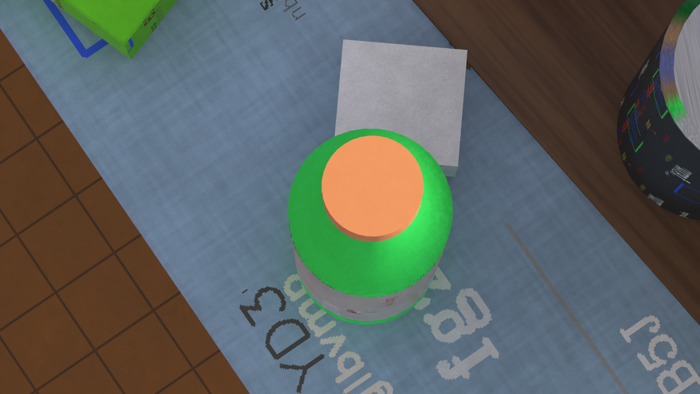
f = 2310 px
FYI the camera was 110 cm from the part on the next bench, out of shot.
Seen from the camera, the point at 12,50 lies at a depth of 167.1 cm.
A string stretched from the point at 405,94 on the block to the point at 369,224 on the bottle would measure 15.8 cm.
